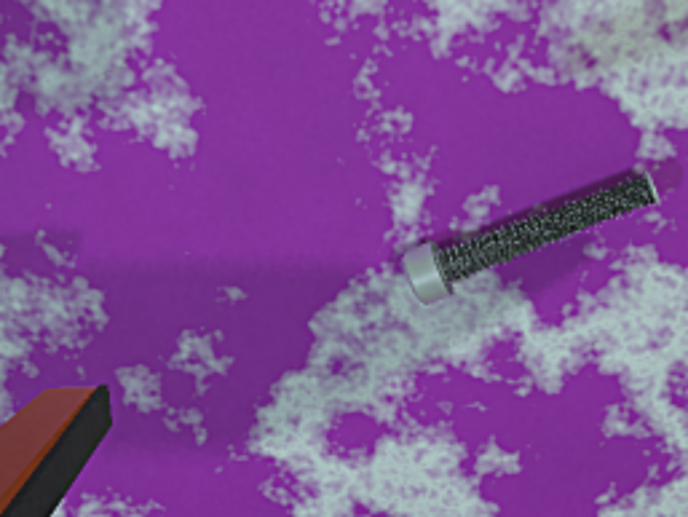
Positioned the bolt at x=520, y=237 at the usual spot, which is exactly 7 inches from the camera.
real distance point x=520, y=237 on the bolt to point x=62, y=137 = 4 inches
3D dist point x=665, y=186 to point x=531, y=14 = 2 inches
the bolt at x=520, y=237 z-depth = 7 inches
